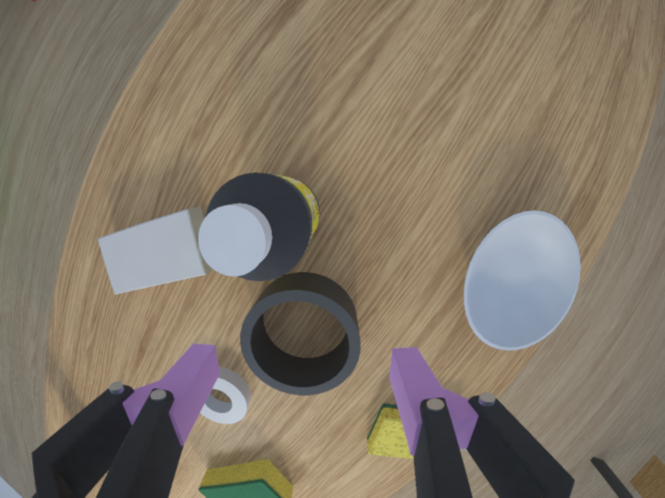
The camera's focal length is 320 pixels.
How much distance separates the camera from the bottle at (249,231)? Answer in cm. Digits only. 12.6
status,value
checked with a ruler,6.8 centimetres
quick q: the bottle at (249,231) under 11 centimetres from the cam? Yes.
